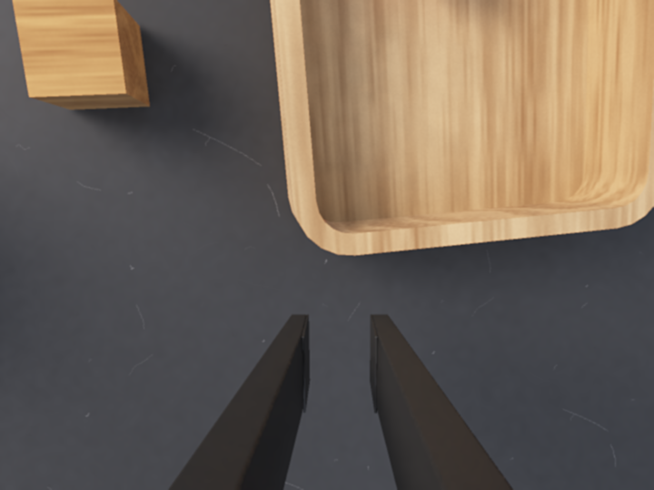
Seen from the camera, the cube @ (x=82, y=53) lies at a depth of 13.7 centimetres.
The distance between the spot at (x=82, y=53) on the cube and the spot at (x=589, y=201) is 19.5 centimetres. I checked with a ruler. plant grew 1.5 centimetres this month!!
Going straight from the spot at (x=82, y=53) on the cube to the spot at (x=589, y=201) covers 19.5 centimetres.
